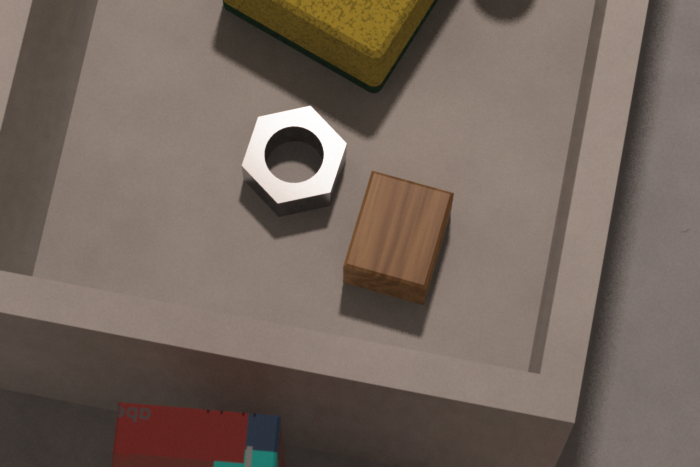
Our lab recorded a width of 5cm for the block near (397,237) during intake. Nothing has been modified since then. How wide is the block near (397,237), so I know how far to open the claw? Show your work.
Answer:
Actual size ≈ 5.0 cm, as given
There's nothing to calculate: the width is 5.0 cm.
